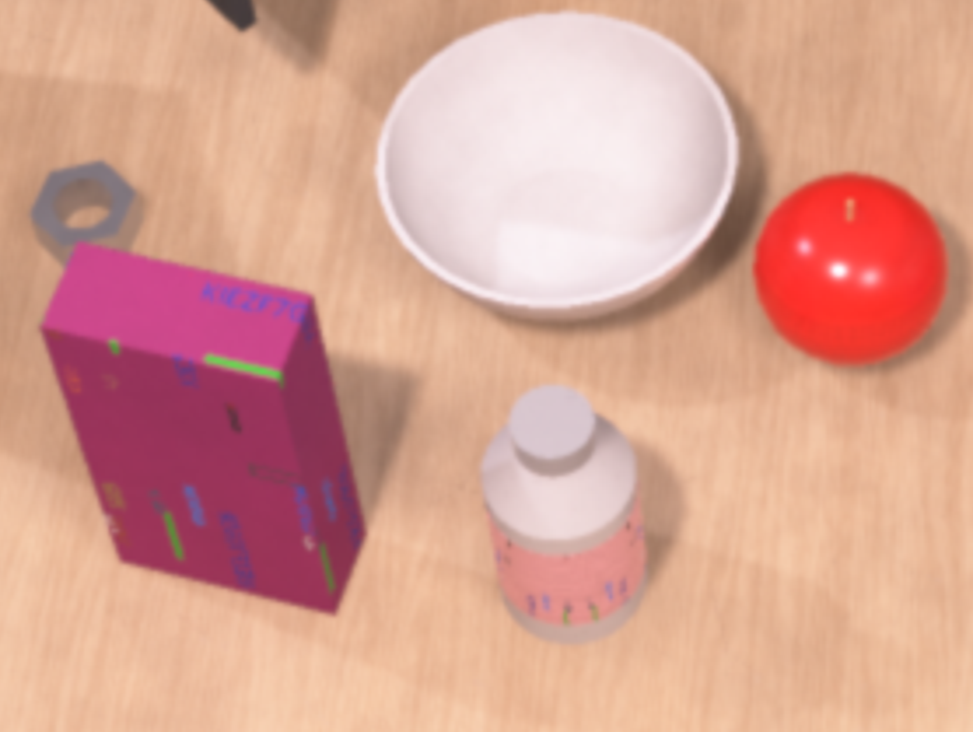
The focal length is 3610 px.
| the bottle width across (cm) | 5 |
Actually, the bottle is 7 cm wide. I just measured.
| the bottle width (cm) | 7 |
